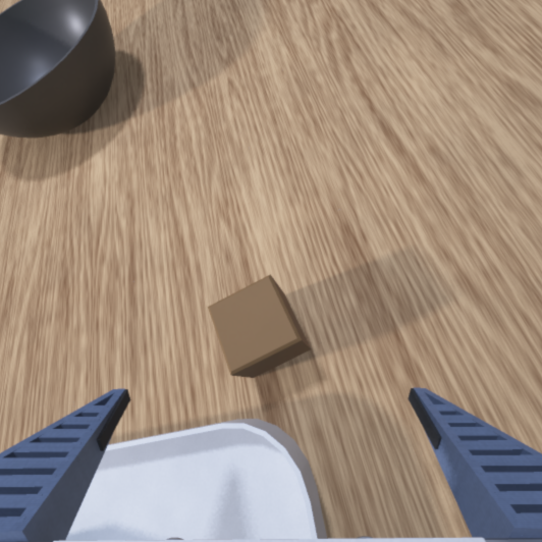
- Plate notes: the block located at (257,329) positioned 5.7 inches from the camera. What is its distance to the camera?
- 5.7 inches.
